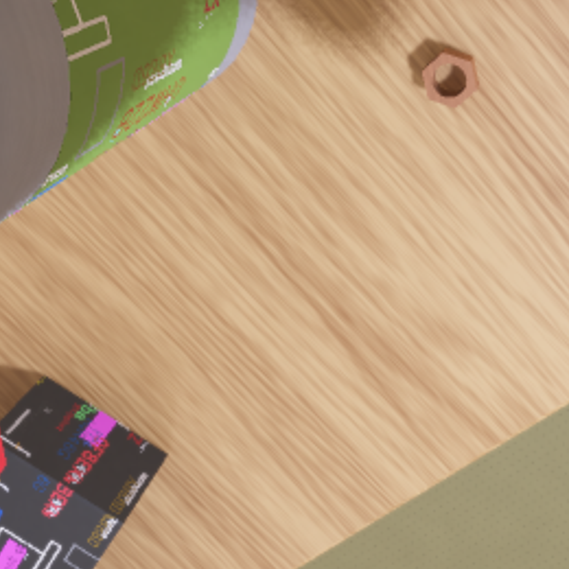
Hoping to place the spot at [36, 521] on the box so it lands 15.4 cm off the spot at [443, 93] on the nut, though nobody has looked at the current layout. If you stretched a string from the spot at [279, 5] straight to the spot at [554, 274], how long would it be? about 10.5 cm
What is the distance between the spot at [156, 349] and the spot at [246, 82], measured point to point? about 9.4 cm
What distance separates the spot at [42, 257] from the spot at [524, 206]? about 14.9 cm
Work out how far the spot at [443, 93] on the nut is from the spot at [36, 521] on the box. about 17.8 cm
